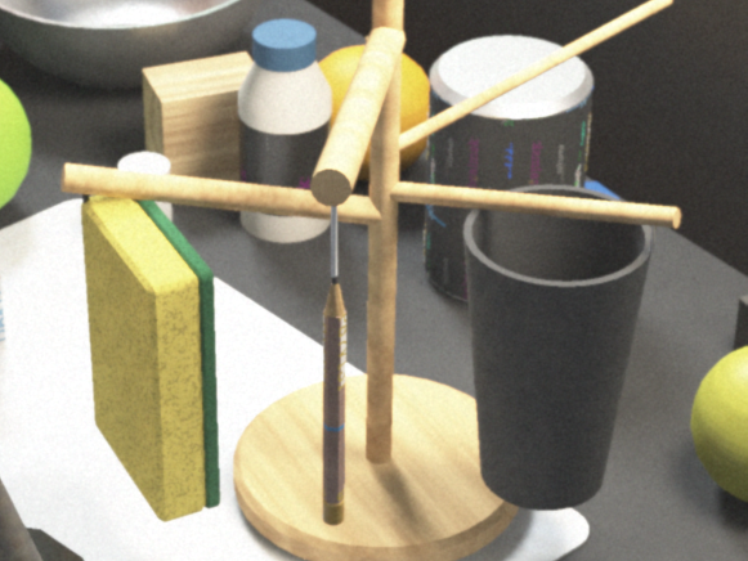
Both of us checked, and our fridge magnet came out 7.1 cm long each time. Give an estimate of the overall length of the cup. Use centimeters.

11.3 centimeters

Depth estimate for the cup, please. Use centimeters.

81.8 centimeters

